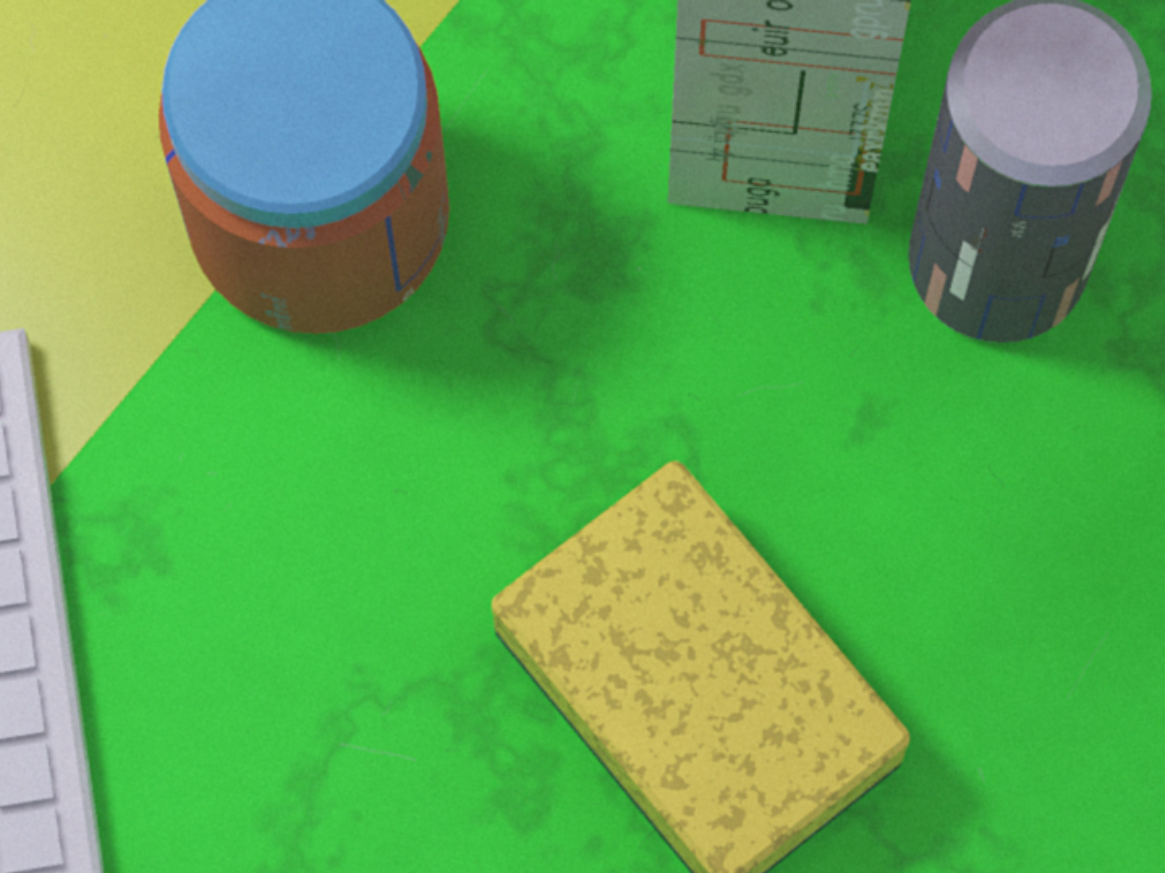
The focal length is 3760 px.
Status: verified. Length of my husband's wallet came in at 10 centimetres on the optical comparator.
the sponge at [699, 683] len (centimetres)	10.6
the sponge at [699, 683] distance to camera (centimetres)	103.7
